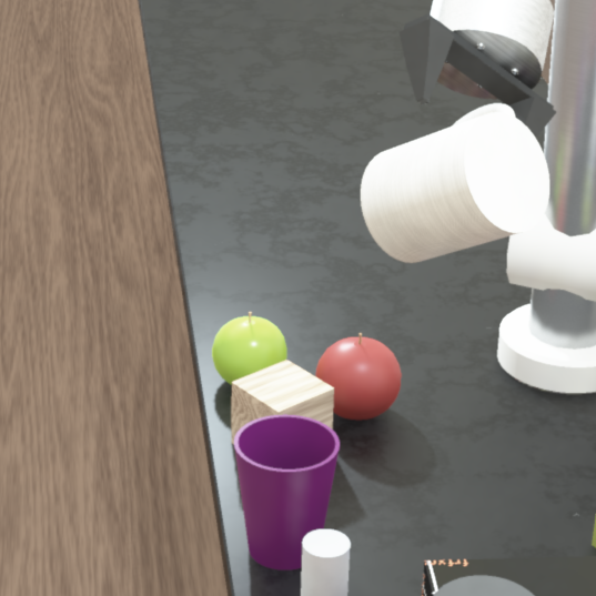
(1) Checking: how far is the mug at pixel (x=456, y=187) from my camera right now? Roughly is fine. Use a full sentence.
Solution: Along the camera's viewing axis, the mug at pixel (x=456, y=187) is 106 centimeters out.
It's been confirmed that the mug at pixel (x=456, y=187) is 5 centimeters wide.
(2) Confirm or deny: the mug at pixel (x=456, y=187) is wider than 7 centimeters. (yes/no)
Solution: No.
